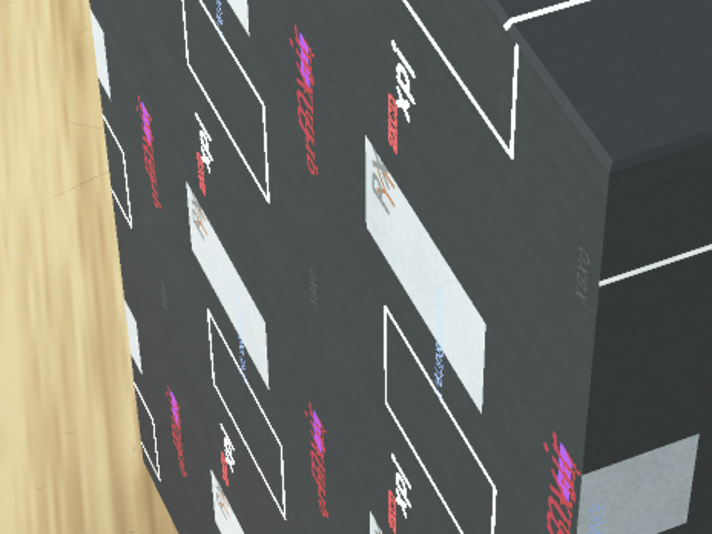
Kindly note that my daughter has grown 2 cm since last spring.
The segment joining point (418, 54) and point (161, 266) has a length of 20 cm.
